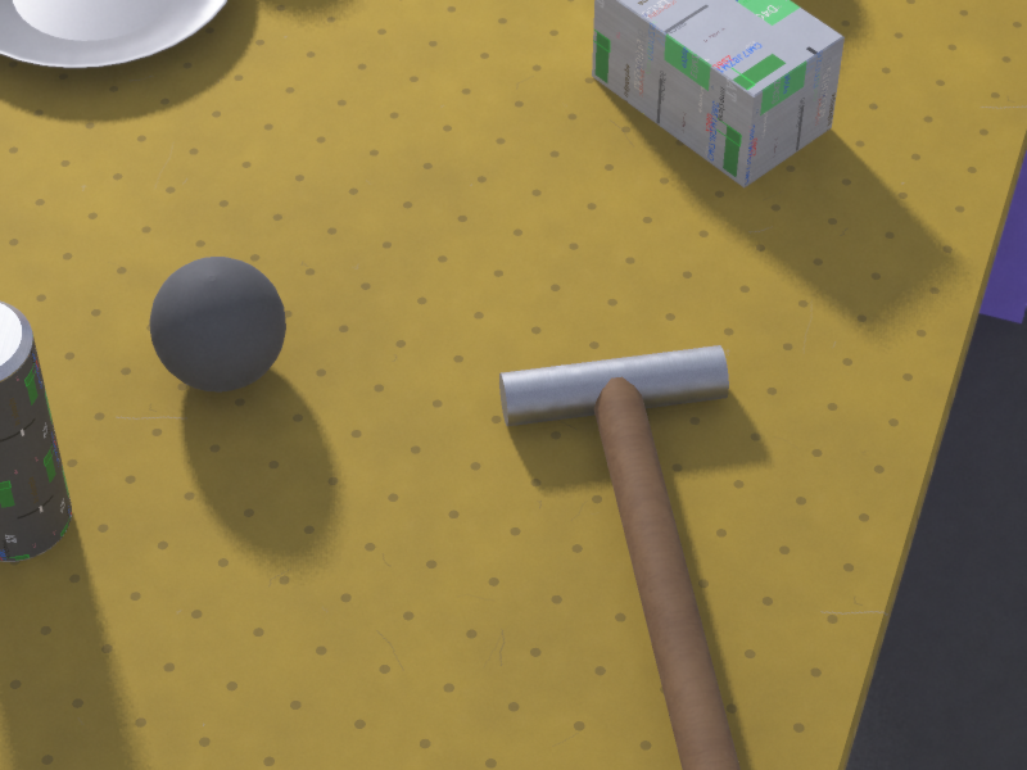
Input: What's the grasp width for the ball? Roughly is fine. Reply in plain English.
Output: 7 cm
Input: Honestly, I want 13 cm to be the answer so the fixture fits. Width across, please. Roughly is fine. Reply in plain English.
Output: I'd say 7 cm.
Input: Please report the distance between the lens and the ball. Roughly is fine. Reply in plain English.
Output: Estimated at 116 cm.
